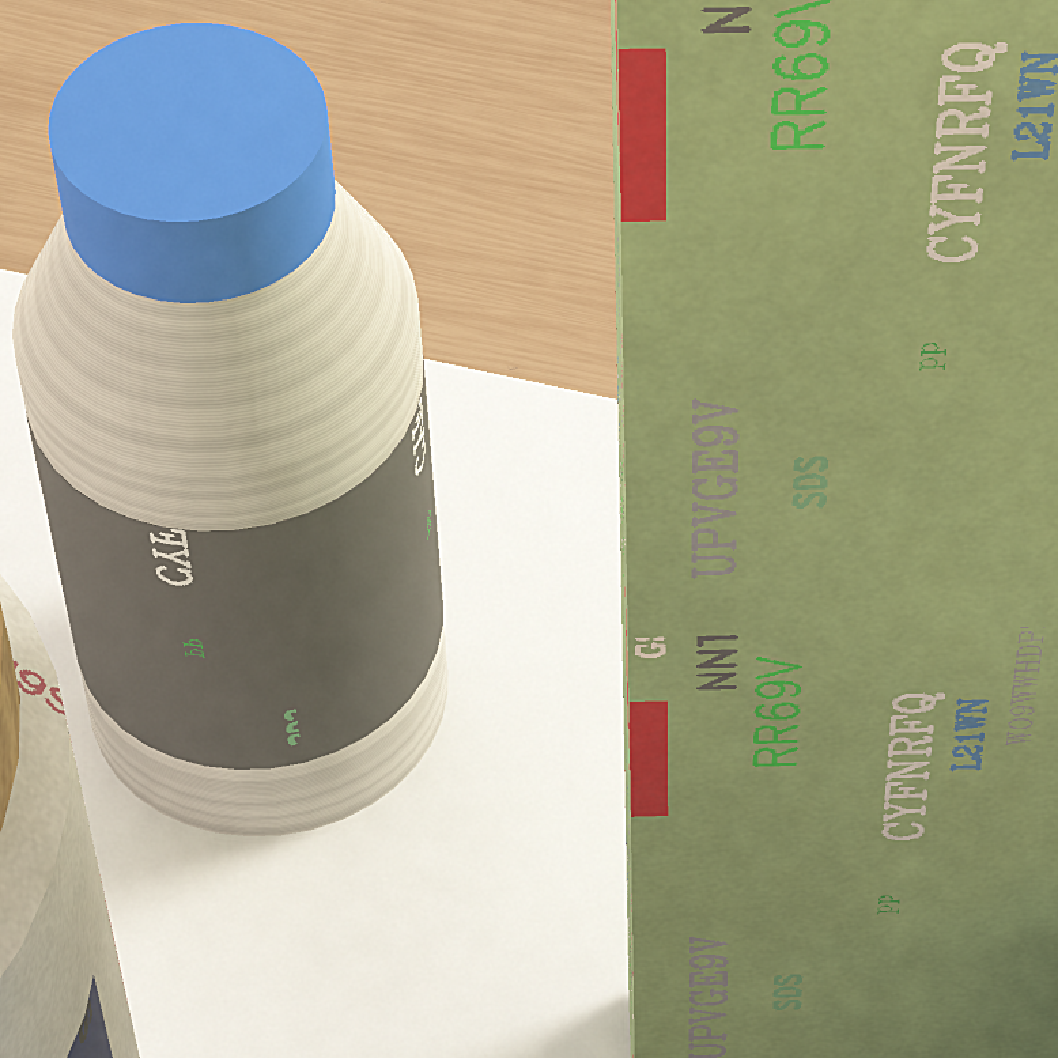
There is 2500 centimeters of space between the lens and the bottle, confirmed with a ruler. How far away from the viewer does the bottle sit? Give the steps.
2500 centimeters can't be right, so I'll go by the picture.
Physical size ≈ 4.5 cm
Opposite edges: (37, 466), (426, 390)
Size in pixels = √((426 - 37)² + (466 - 390)²) = 396 px
Focal length ≈ 3810 px
Depth = focal length × physical size / size in pixels = 3810 × 4.5 / 396 = 43.3 cm
